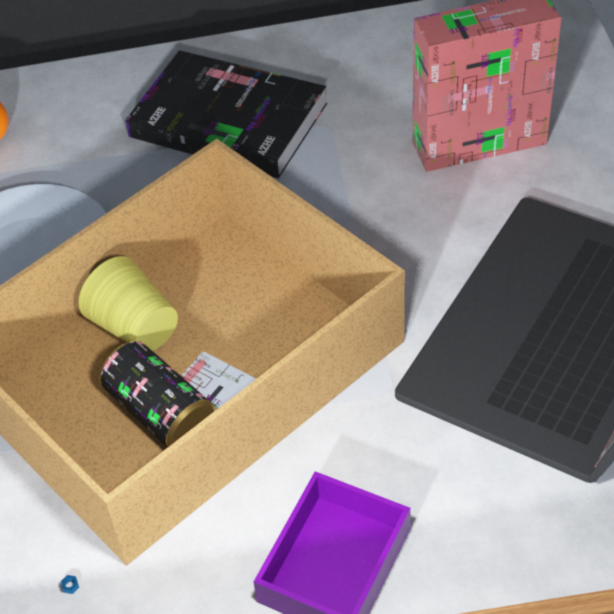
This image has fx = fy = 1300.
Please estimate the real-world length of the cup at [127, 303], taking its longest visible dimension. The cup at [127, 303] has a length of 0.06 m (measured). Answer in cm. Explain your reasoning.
True span = 6.0 cm (given)
There's nothing to calculate: the length is 6.0 cm.
